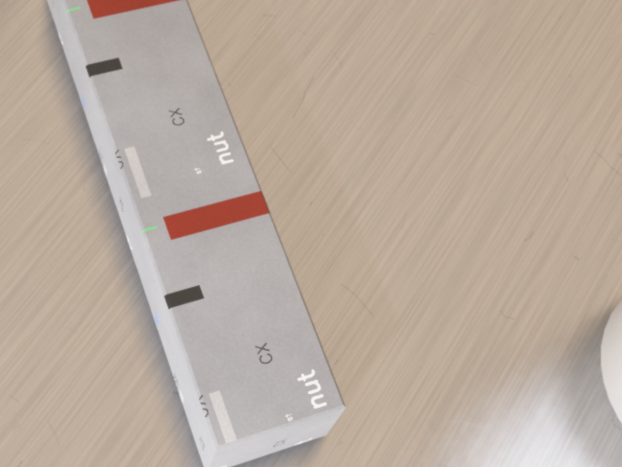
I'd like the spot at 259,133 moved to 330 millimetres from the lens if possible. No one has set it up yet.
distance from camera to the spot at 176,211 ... 363 millimetres
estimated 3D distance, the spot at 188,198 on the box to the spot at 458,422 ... 117 millimetres
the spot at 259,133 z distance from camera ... 419 millimetres
